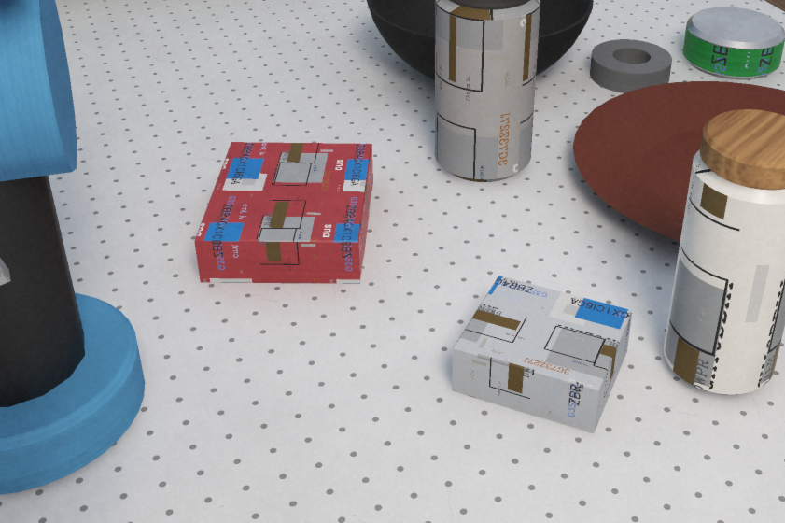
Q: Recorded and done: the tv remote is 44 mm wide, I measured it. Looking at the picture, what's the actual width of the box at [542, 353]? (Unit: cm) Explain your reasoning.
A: Distance from the camera ≈ 53.3 cm
Edge pixels: (466, 327), (617, 373)
Size in pixels = √((617 − 466)² + (373 − 327)²) = 158 px
Focal length ≈ 1020 px
True size = distance from the camera × size in pixels ÷ focal length = 53.3 × 158 ÷ 1020 = 8.3 cm
